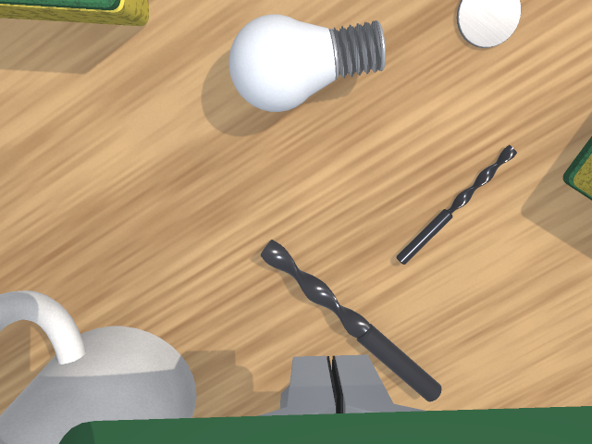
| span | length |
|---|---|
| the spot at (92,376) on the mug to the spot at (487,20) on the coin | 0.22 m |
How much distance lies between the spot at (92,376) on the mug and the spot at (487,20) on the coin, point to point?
Using the given value, 0.22 m.
